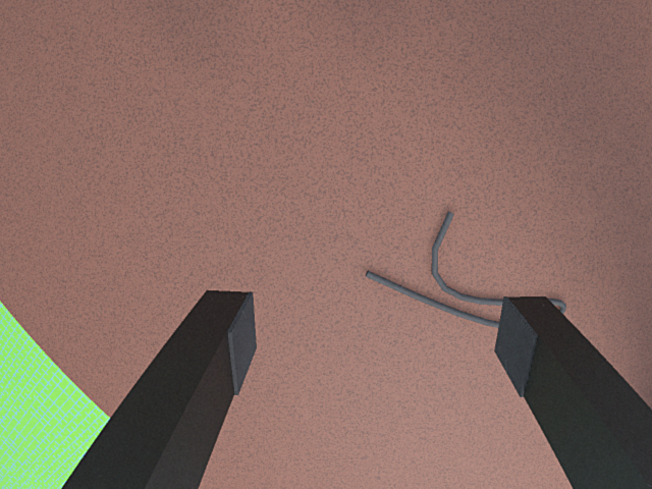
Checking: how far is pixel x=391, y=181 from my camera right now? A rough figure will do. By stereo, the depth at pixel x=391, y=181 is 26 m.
I think there's been a mix-up: it looks like 26 centimetres, not 26 m.
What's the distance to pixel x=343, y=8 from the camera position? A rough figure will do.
24 centimetres
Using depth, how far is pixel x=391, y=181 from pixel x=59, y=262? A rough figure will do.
25 centimetres
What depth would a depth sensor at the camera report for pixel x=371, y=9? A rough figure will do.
24 centimetres
